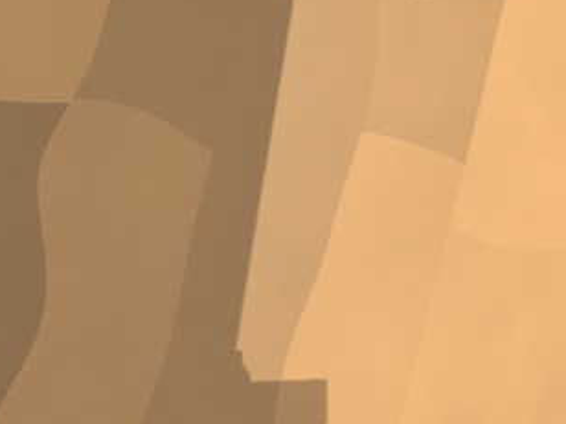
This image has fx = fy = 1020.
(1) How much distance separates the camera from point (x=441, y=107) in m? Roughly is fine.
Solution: 0.3
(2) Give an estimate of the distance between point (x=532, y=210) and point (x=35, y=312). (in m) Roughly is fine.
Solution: 0.15
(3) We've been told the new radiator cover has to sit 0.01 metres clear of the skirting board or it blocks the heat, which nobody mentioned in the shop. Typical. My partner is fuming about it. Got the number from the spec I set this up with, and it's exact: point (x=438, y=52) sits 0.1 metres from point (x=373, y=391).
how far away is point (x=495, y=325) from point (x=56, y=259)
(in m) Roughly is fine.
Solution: 0.13
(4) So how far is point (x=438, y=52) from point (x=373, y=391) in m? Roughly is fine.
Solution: 0.1
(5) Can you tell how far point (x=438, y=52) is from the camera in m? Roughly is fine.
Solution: 0.29
